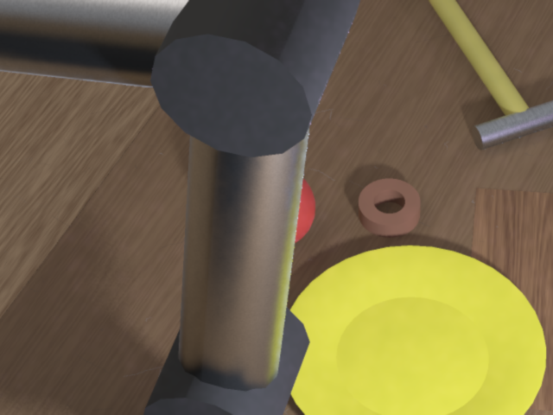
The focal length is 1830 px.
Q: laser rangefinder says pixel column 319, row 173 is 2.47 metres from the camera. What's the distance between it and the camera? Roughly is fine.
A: 2.47 metres
